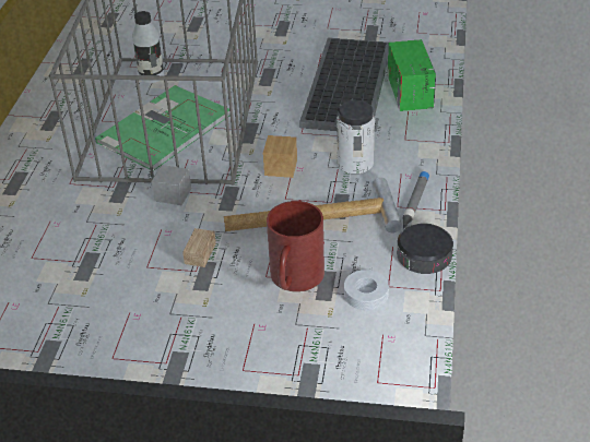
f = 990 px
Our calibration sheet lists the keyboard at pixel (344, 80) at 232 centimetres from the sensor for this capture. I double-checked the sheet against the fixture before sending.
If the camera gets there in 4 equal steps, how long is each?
58 centimetres
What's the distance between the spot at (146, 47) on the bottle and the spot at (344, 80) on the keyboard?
47 centimetres
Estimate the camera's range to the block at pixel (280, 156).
205 centimetres
